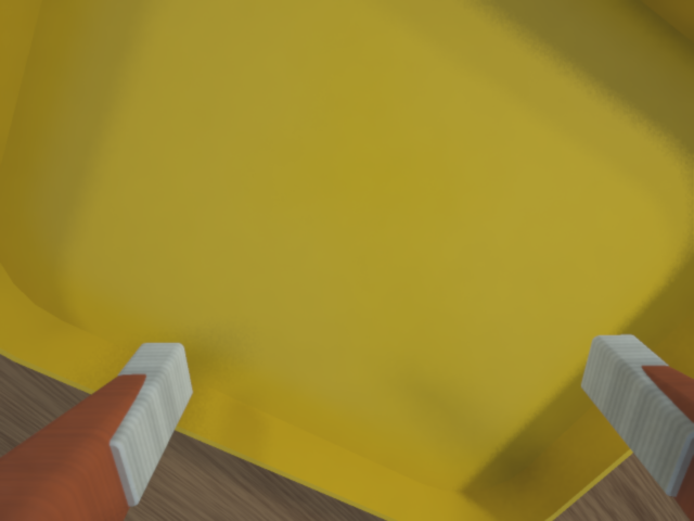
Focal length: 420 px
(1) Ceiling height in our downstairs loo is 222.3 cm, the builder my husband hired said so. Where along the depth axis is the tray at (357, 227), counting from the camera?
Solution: 16.7 cm, roughly.
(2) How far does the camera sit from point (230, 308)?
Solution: That's 18.3 cm.
